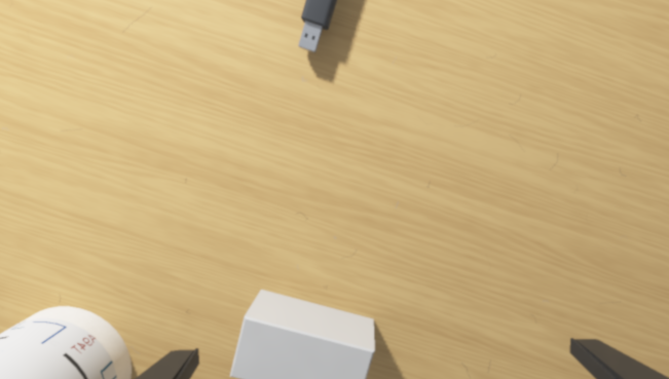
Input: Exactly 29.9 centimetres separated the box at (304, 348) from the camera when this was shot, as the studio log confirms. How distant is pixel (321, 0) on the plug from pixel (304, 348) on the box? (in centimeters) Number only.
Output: 22.1
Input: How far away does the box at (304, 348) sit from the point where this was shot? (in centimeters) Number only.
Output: 29.9
